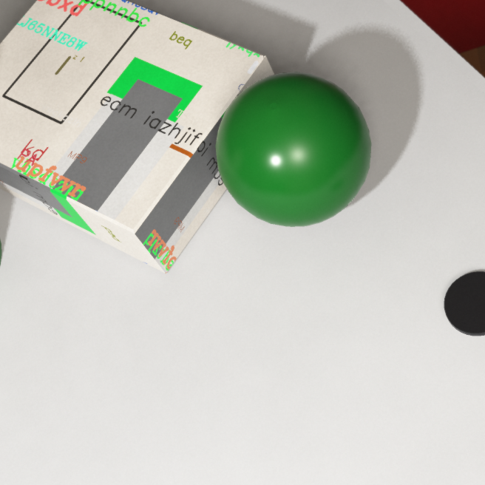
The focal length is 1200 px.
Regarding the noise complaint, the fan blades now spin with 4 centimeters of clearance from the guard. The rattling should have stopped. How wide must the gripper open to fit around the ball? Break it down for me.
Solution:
Distance: about 35.1 cm
Edge pixels: (229, 106), (357, 192)
Size in pixels = sqrt((357 - 229)^2 + (192 - 106)^2) = 154 px
Physical size = distance * size in pixels / focal length = 35.1 * 154 / 1200 = 4.5 cm
